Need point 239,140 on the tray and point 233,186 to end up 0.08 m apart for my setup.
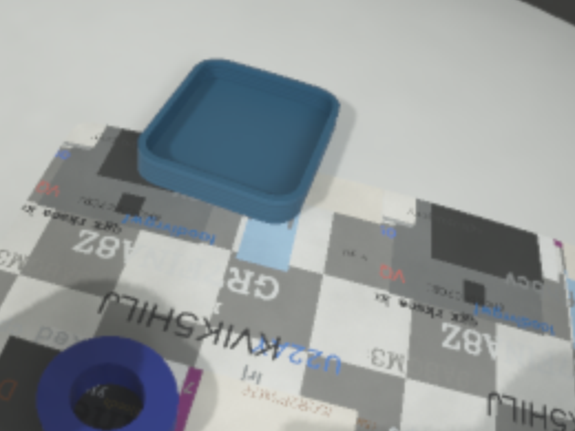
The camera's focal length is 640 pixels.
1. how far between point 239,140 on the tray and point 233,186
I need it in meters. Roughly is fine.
0.06
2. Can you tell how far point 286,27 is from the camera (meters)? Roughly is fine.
0.51
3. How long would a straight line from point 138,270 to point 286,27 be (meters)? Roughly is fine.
0.28
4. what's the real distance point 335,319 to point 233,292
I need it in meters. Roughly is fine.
0.05
